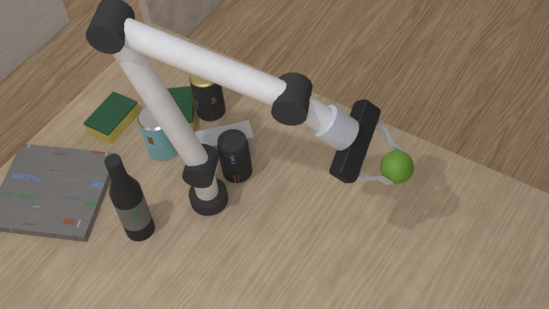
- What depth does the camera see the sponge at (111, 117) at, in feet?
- The sponge at (111, 117) sits about 5.2 feet away.
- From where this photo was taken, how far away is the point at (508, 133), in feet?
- Estimated at 8.4 feet.
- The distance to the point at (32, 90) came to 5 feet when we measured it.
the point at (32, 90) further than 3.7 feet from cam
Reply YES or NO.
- YES
